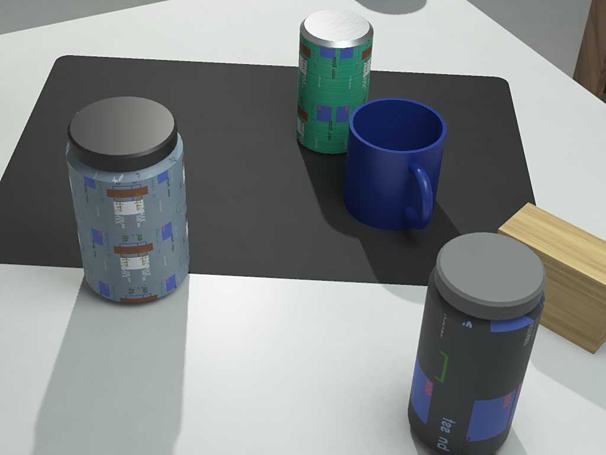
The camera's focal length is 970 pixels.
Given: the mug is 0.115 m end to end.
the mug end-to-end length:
0.115 m.
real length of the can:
0.133 m.
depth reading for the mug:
0.796 m.
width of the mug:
0.079 m.
